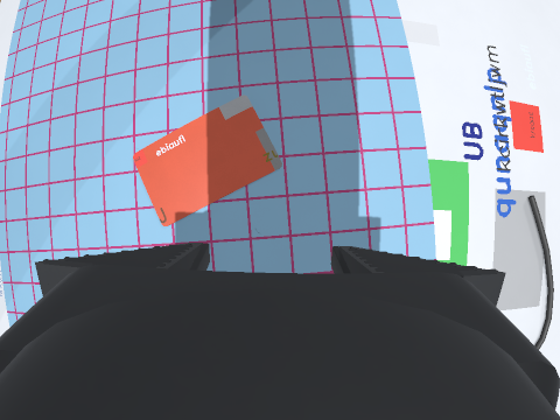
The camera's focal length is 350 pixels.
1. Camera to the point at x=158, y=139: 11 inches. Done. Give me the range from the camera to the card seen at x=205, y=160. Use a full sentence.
The distance between the lens and the card seen at x=205, y=160 is 11 inches.
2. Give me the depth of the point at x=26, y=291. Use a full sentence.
The range from the camera to the point at x=26, y=291 is 11 inches.
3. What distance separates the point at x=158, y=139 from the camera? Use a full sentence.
Along the camera's viewing axis, the point at x=158, y=139 is 11 inches out.
